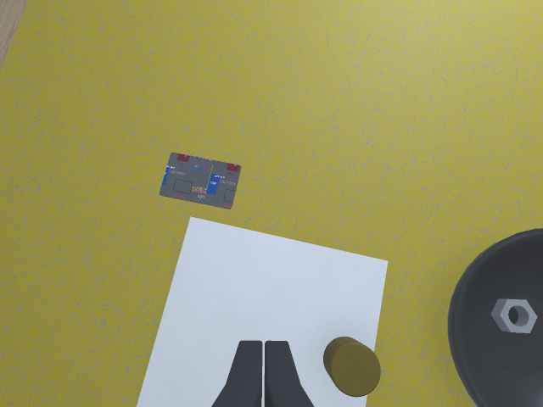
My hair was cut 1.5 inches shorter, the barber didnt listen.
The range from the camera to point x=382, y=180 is 16.9 inches.
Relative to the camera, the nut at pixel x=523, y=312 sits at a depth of 15 inches.
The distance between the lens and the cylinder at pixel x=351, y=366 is 13.1 inches.
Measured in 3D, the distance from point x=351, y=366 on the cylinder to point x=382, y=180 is 8.1 inches.
